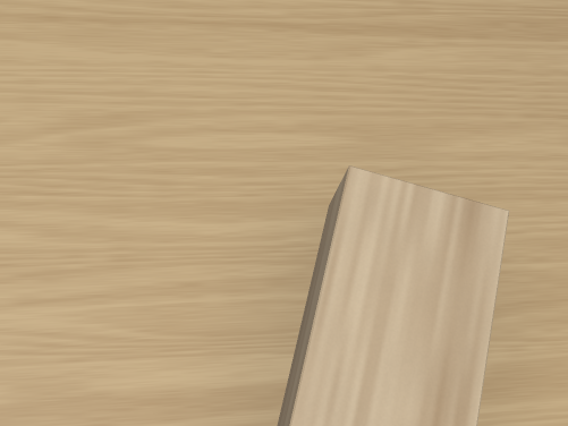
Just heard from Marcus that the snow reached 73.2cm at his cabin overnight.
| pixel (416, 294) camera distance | 28cm. |
